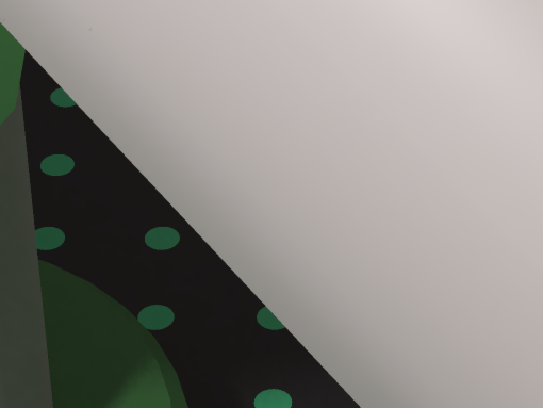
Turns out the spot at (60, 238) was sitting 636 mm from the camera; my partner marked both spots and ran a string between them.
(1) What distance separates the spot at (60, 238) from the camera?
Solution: 636 mm.
